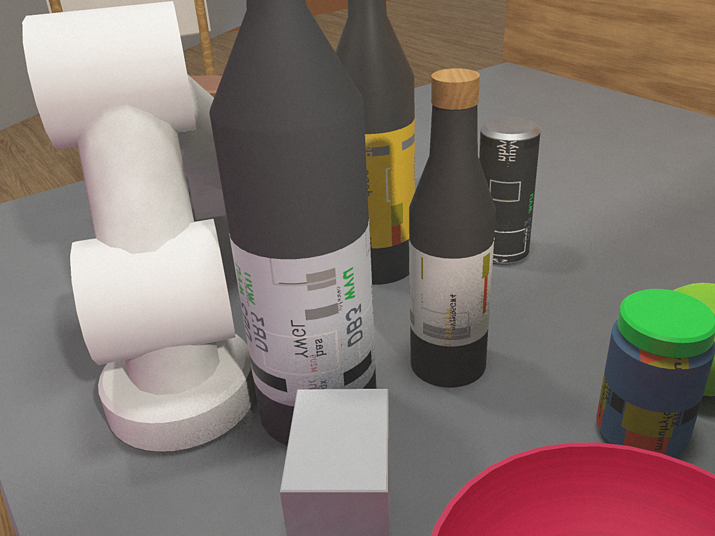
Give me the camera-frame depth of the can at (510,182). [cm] Approximately 62.6 cm.
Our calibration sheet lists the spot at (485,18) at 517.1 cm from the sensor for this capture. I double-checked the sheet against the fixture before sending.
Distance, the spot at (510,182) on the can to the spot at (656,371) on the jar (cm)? Approximately 26.2 cm.
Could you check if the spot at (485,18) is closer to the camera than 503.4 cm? Nope.
